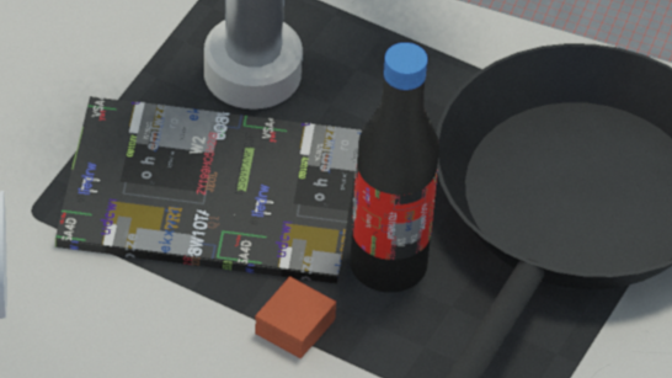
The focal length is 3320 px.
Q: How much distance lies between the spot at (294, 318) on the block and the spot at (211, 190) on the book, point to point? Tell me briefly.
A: ~15 centimetres
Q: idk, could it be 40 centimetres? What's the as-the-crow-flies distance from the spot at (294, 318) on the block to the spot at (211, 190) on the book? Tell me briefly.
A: It comes to 15 centimetres.
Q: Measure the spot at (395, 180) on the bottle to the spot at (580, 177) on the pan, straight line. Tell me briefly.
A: About 23 centimetres apart.
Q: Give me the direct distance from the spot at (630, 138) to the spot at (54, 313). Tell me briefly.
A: Roughly 49 centimetres.
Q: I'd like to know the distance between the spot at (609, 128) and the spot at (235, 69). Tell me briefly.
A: About 30 centimetres apart.
